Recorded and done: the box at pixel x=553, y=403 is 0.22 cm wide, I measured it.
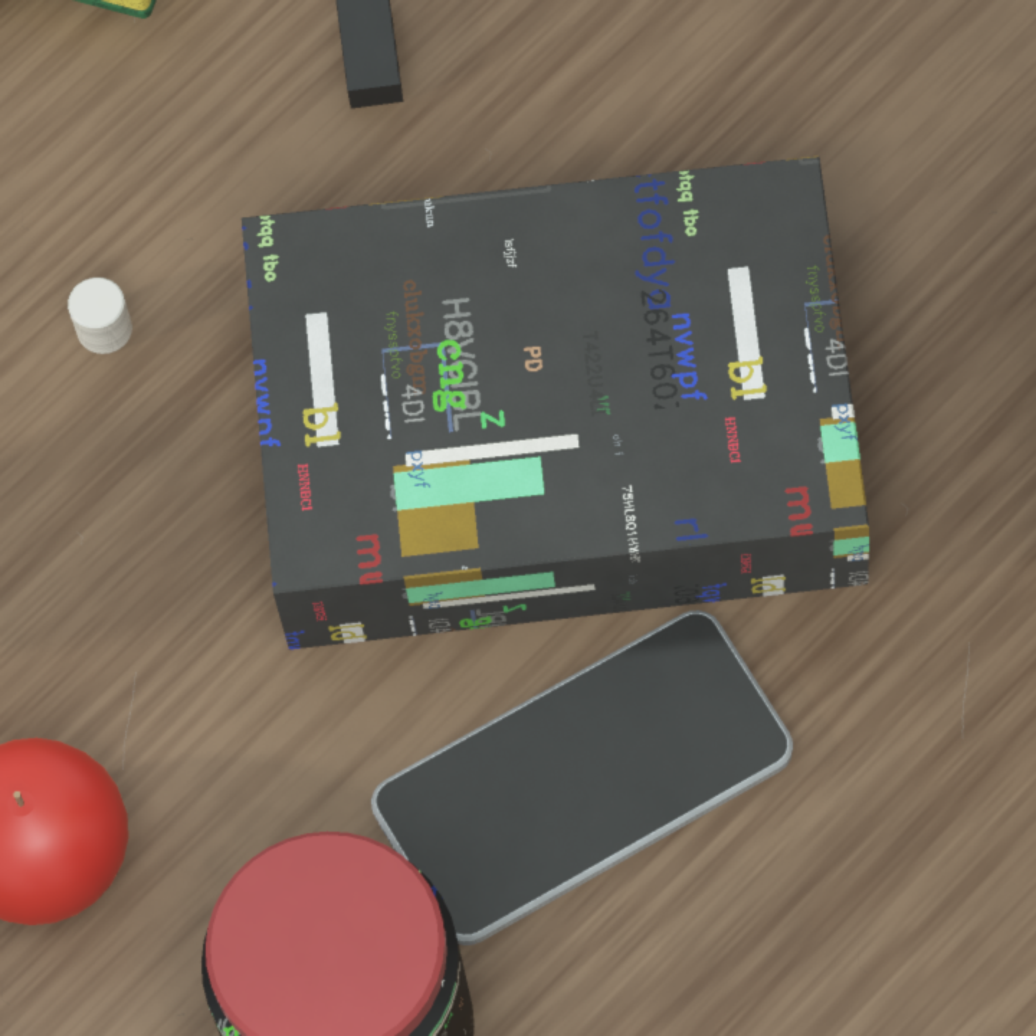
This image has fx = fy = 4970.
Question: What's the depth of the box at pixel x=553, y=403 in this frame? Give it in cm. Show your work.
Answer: 0.22 cm can't be right, so I'll go by the picture.
Physical span ≈ 22.0 cm
Opposite edges: (259, 434), (846, 369)
Span in the image = √((846 − 259)² + (434 − 369)²) = 591 px
Distance = focal length × physical span ÷ span in the image = 4970 × 22.0 ÷ 591 = 185.0 cm
